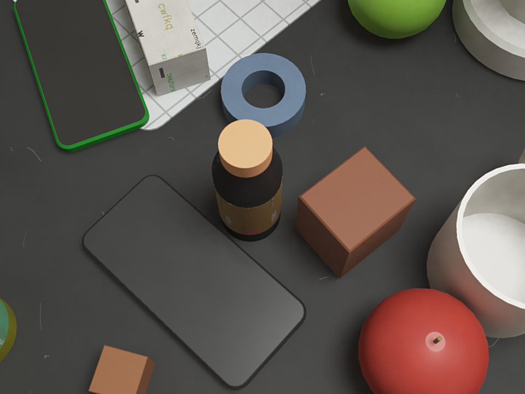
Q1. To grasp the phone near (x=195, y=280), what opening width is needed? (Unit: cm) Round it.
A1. 7 cm.

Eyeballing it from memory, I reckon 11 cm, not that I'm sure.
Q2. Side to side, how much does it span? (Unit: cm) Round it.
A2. 7 cm.

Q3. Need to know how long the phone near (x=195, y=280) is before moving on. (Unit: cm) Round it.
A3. 15 cm.

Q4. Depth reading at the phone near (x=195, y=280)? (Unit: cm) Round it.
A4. 45 cm.

